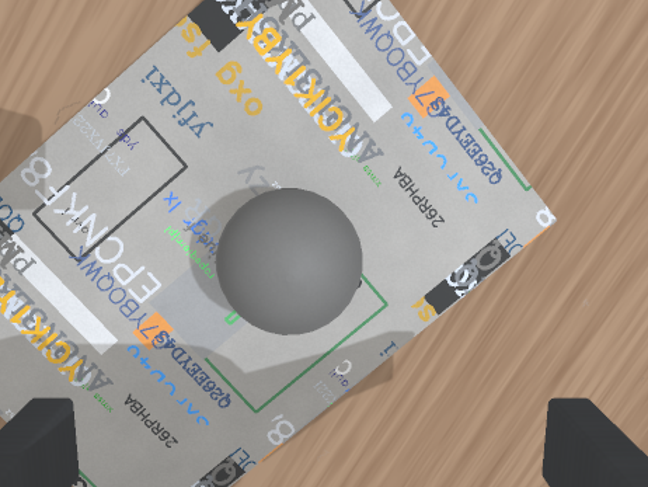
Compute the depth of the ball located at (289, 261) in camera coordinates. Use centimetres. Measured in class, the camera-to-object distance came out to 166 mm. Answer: 16.6
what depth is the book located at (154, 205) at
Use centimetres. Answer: 20.9
